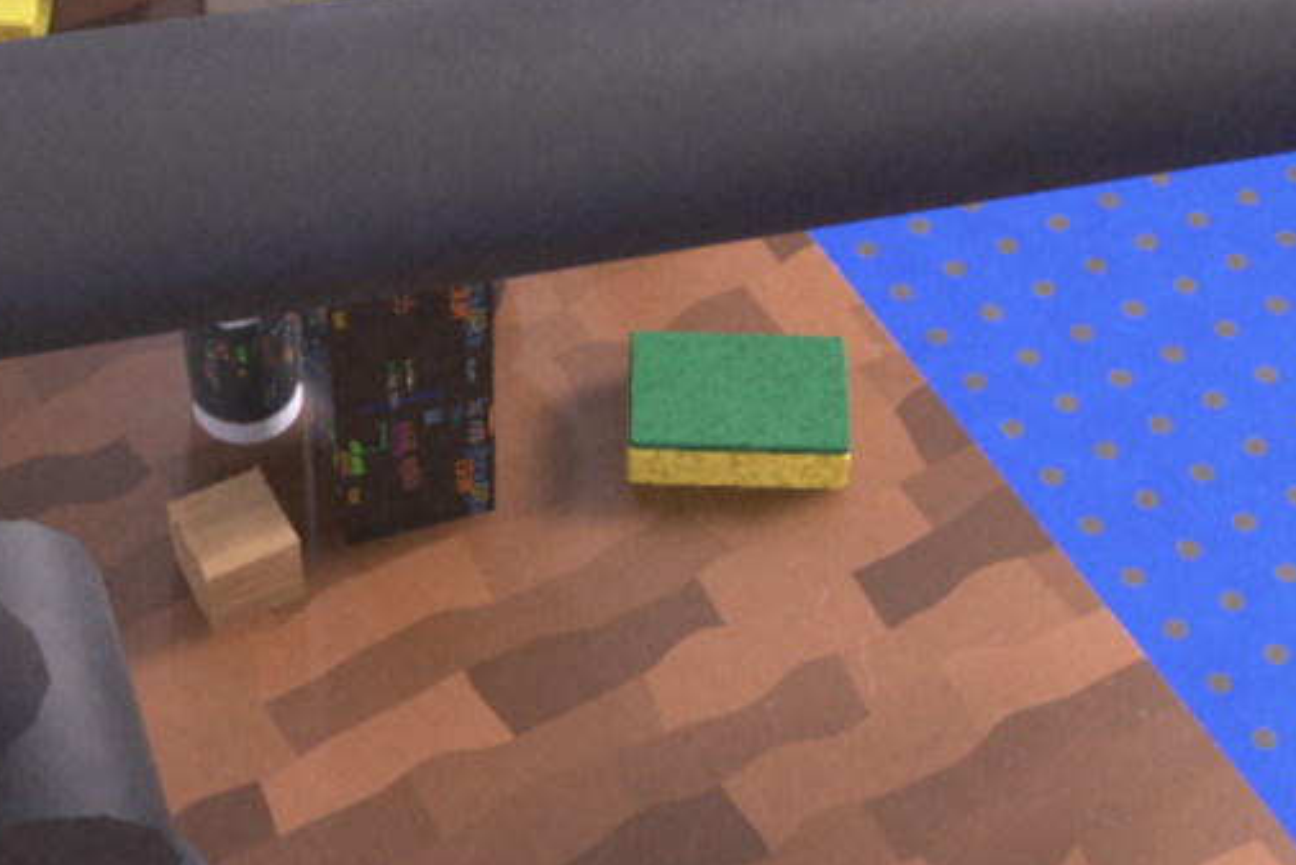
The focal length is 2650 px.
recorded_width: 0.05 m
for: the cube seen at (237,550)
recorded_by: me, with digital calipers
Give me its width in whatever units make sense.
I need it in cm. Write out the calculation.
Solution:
True size = 5.0 cm (given)
No estimate is needed, so the answer is 5.0 cm.
